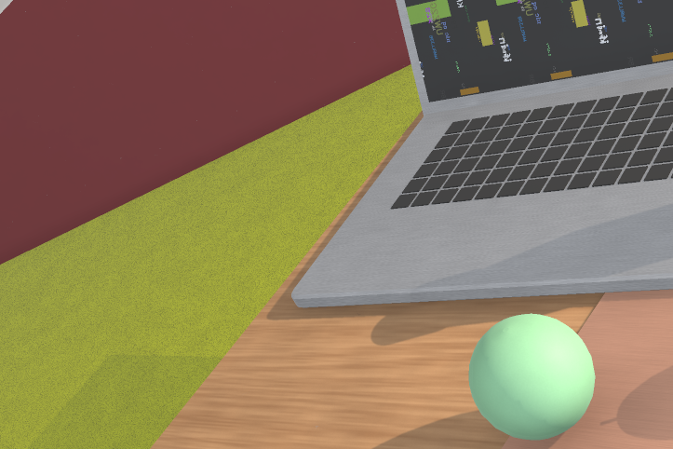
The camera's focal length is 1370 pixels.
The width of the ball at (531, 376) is 6.5 centimetres.
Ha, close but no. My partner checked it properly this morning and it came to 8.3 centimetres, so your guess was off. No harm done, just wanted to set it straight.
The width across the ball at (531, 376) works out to 8.3 centimetres.
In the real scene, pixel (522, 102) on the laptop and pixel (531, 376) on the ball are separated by 50.7 centimetres, point to point.
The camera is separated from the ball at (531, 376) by 89.3 centimetres.
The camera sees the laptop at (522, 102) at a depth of 135.3 centimetres.
